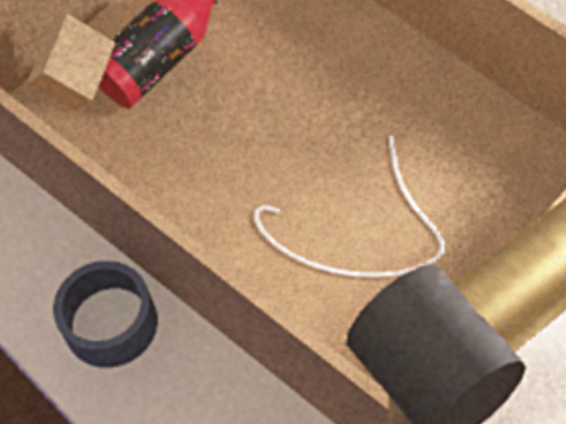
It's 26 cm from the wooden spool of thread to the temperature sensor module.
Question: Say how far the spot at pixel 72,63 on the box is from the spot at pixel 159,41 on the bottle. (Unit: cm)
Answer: 11

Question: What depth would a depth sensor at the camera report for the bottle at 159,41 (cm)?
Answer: 176

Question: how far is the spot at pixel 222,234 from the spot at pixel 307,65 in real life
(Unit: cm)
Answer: 21

